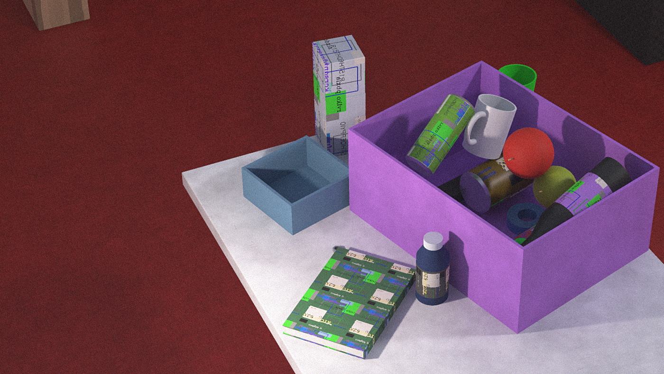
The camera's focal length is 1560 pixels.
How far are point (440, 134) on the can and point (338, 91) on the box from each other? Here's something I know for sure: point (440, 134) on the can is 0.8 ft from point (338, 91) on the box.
0.8 ft
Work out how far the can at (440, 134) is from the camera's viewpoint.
approximately 8.5 ft
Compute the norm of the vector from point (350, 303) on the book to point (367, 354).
approximately 0.3 ft
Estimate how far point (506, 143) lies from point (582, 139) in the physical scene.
approximately 0.5 ft
